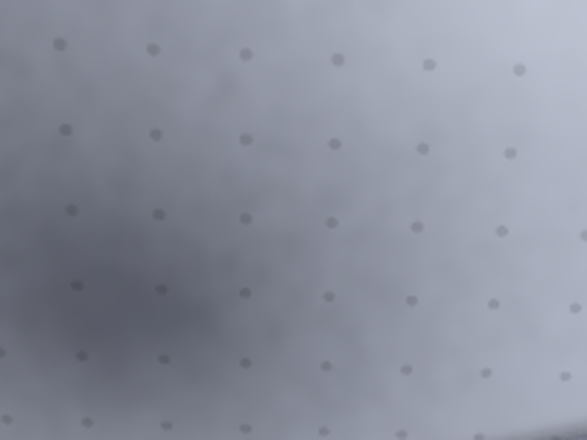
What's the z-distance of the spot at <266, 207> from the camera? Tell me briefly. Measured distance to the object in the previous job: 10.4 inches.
6.6 inches, roughly.
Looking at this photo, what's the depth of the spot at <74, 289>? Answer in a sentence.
The depth is 7 inches.
